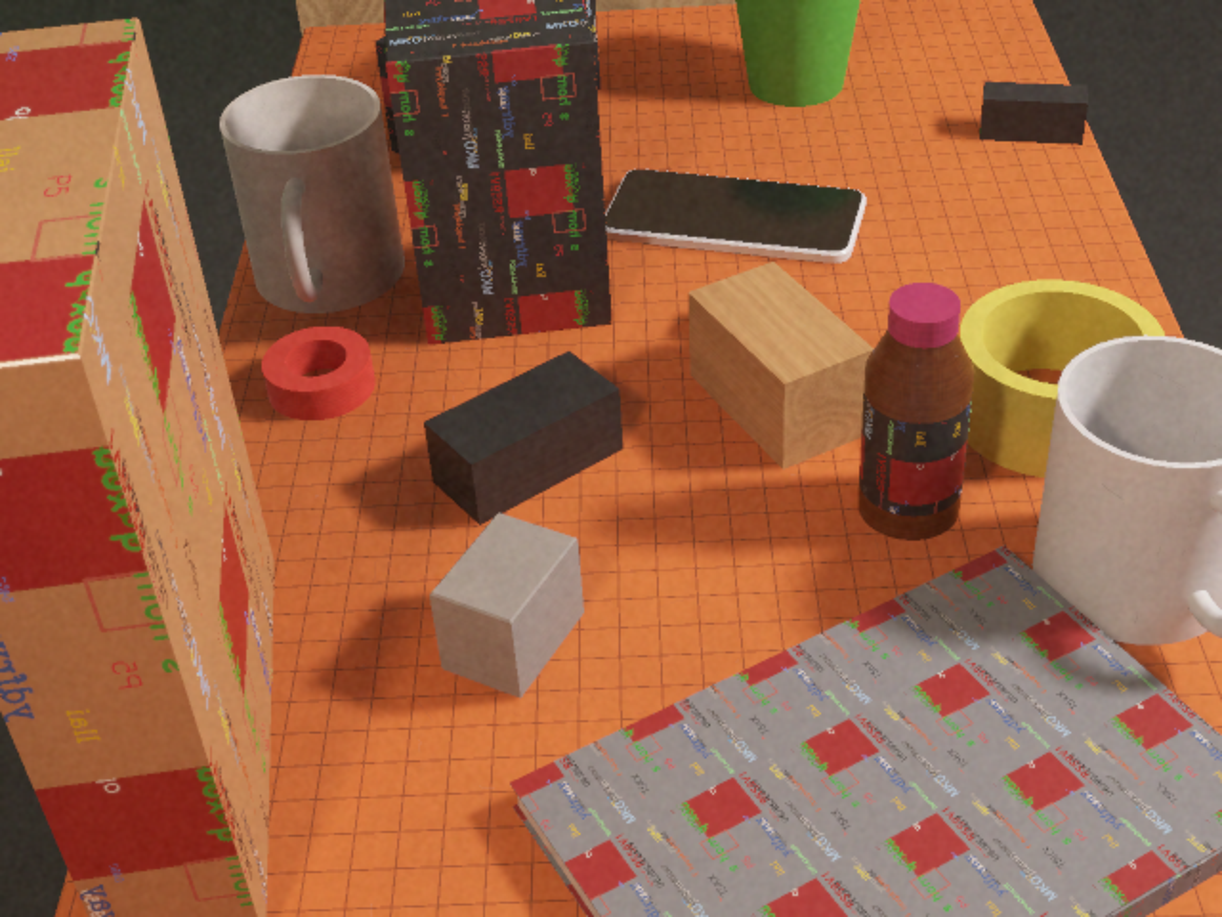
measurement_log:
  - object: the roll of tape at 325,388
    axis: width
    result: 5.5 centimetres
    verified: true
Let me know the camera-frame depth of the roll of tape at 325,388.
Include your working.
True size: about 5.5 cm (your figure)
Opposite edges: (265, 384), (372, 362)
Size in pixels = sqrt((372 - 265)^2 + (384 - 362)^2) = 109 px
Focal length: about 1710 px
Depth = focal length * true size / size in pixels = 1710 * 5.5 / 109 = 86.3 cm
